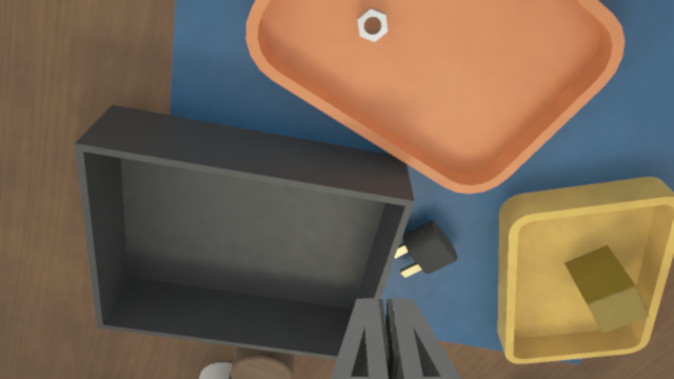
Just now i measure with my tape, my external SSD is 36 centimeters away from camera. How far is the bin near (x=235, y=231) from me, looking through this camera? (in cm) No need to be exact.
~37 centimeters
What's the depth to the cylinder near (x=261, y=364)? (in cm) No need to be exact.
~41 centimeters
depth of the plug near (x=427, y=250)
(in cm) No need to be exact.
~35 centimeters
